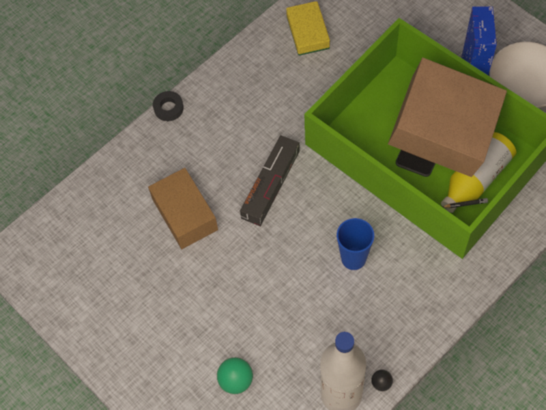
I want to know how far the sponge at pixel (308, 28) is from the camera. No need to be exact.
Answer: approximately 2.2m
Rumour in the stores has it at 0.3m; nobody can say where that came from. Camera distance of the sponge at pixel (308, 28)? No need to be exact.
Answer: approximately 2.2m
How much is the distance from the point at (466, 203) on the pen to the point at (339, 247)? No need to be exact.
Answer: approximately 0.3m
